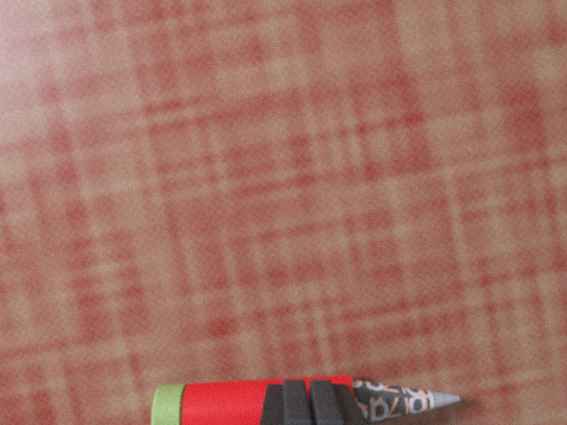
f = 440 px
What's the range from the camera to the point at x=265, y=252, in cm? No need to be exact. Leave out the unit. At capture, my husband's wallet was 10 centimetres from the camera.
14
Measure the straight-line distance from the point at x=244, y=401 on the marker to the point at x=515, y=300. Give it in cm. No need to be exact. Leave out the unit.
9
